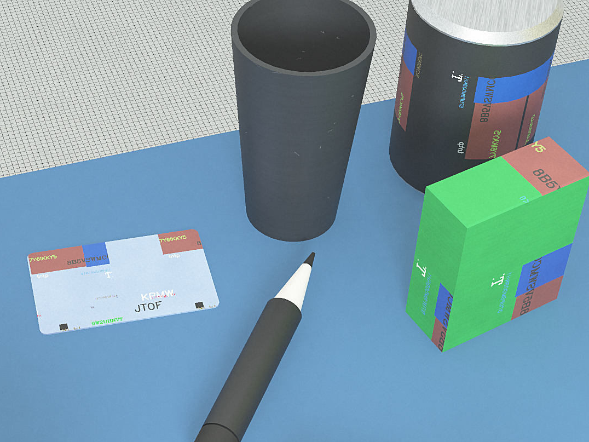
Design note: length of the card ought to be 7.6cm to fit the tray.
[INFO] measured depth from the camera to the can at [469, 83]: 64.2cm
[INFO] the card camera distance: 65.4cm
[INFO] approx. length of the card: 8.6cm
